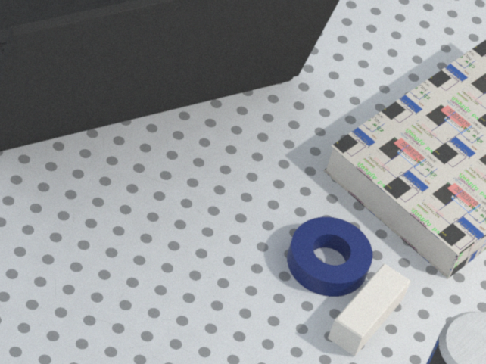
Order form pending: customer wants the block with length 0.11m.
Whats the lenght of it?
0.08m.
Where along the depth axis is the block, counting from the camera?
1.49m.
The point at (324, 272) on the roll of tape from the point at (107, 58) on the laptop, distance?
0.25m.
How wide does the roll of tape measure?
0.07m.
